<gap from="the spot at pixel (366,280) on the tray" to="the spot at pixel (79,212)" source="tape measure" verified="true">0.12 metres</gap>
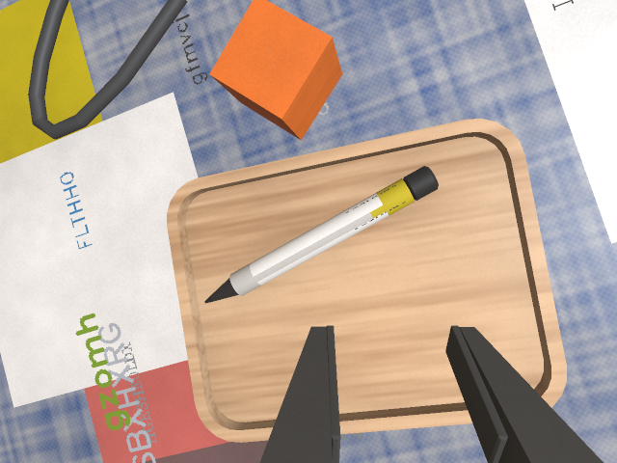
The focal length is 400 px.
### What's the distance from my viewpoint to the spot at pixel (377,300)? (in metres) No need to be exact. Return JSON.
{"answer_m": 0.14}

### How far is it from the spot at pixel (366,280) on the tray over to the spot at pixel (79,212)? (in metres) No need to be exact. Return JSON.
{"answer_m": 0.12}

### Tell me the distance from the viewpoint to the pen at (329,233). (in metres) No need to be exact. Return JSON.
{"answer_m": 0.13}

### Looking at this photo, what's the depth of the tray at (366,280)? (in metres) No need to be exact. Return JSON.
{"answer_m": 0.14}

